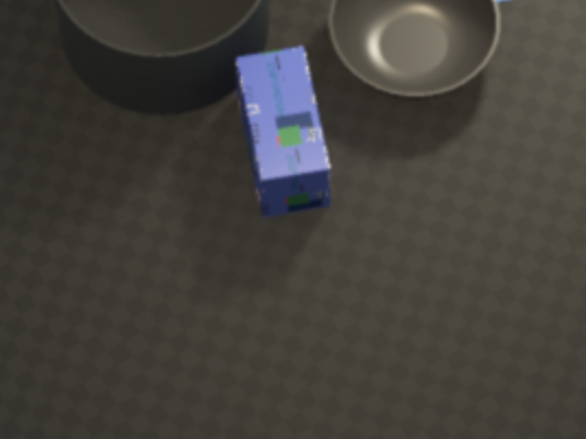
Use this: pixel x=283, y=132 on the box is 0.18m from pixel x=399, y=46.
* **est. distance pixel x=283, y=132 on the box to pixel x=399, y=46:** 0.18m
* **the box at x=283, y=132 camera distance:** 3.53m
